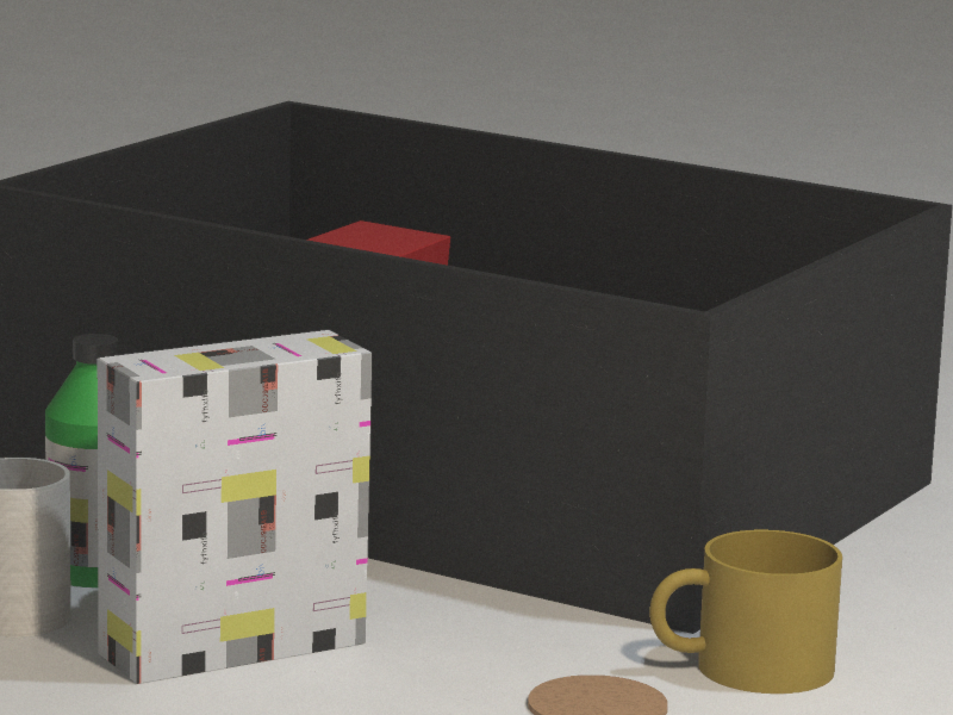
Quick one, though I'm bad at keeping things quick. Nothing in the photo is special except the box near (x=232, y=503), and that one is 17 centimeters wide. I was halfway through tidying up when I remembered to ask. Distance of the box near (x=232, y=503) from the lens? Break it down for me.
Real size ≈ 17.0 cm (from the question)
Edge pixels: (98, 507), (367, 507)
Size in pixels = 367 - 98 = 269 px
Focal length ≈ 3260 px
Distance from the camera = focal length · real size / size in pixels = 3260 · 17.0 / 269 = 206.0 cm
